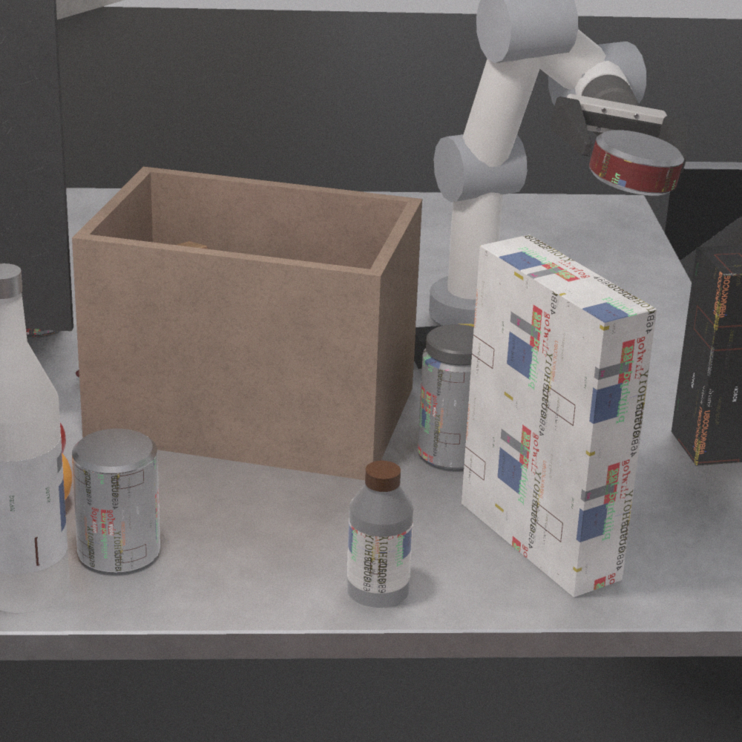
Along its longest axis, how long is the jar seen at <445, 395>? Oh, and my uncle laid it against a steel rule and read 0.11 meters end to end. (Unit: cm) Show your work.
Physical size: about 11.0 cm, as given
So the length is 11.0 cm.
